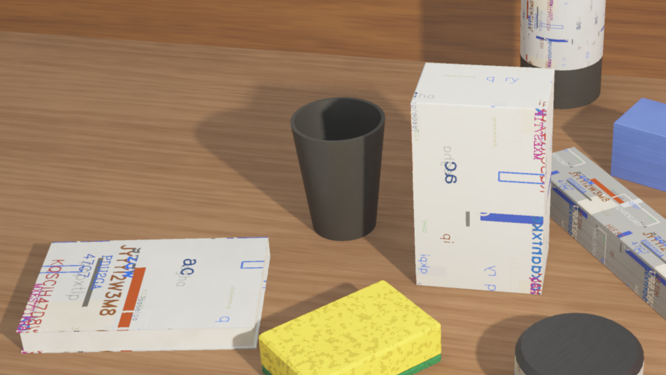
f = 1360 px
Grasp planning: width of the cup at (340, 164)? 0.063 m
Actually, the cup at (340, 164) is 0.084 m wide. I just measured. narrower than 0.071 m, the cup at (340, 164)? No
